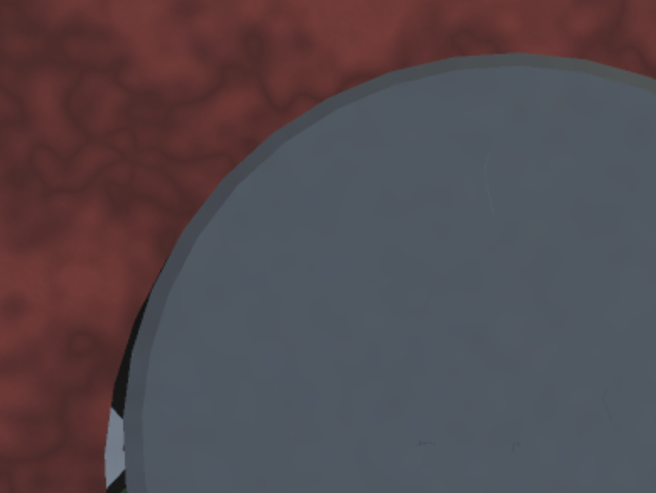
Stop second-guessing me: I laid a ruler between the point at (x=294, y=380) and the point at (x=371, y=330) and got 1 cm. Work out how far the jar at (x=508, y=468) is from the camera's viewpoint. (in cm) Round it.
37 cm.
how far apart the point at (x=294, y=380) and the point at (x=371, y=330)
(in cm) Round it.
1 cm.
